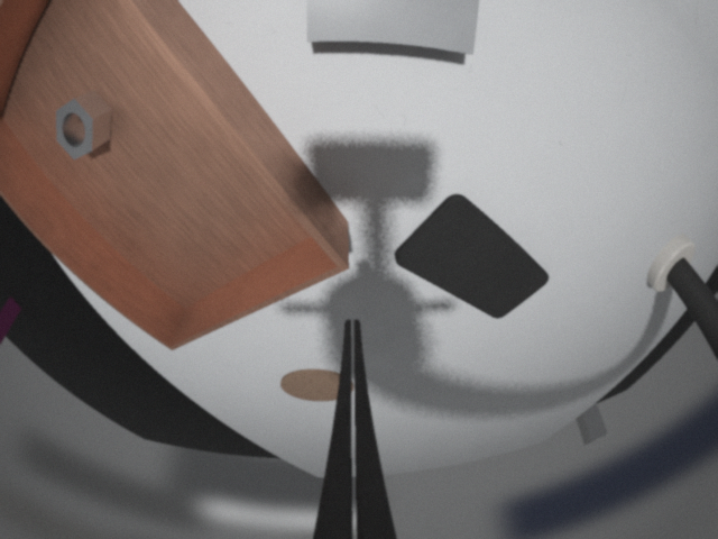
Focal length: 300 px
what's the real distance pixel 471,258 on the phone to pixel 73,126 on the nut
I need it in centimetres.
31.4

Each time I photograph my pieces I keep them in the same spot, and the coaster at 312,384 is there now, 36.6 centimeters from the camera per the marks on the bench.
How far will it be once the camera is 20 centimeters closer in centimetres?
16.6

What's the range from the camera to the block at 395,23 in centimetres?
10.4

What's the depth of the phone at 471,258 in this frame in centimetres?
22.1

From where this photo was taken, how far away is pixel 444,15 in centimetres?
10

